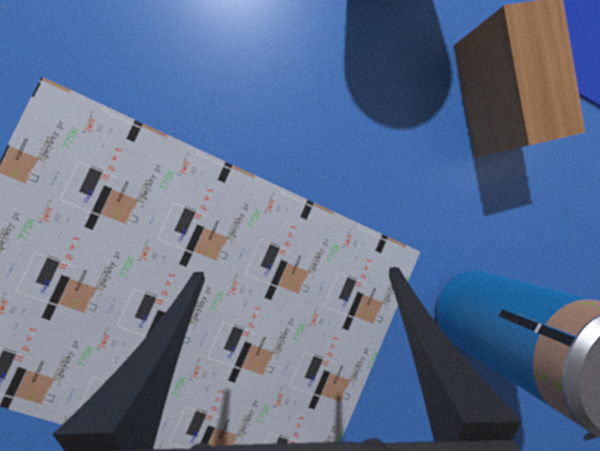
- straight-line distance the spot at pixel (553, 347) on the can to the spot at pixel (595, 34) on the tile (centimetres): 29.1
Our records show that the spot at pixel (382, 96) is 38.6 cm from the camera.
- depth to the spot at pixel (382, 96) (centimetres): 38.6
